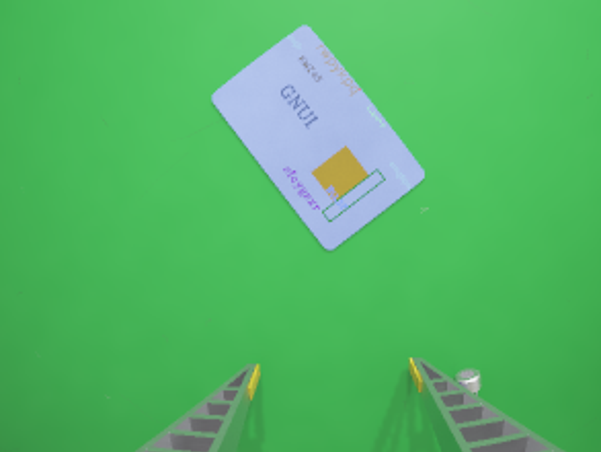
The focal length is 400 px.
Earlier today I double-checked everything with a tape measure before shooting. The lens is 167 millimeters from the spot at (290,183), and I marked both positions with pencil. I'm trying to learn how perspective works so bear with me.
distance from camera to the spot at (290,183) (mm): 167
